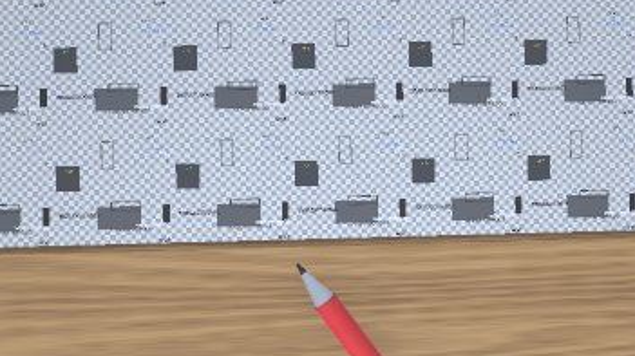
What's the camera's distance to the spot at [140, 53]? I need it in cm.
101
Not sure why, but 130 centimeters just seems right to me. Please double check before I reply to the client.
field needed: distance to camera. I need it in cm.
101
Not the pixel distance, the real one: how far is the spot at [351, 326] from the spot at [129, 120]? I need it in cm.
85.9
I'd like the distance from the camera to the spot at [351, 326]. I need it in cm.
25.4
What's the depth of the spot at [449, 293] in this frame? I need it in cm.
26.3
